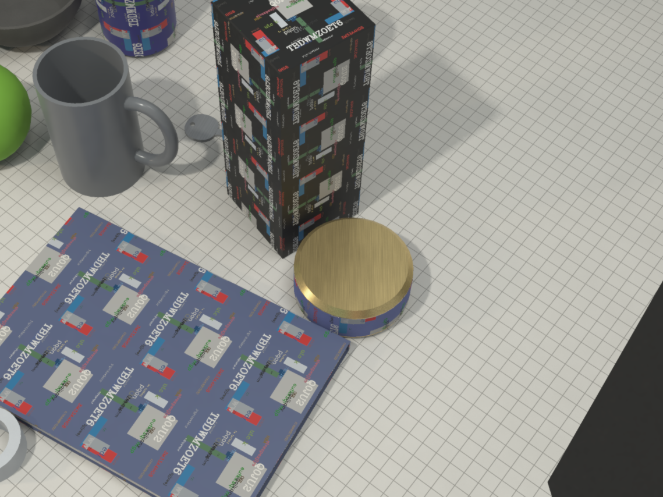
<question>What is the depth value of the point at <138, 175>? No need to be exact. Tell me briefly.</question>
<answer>0.8 metres.</answer>
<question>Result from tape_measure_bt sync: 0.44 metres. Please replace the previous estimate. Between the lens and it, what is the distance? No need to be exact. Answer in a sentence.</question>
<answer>The answer is 0.44 metres.</answer>
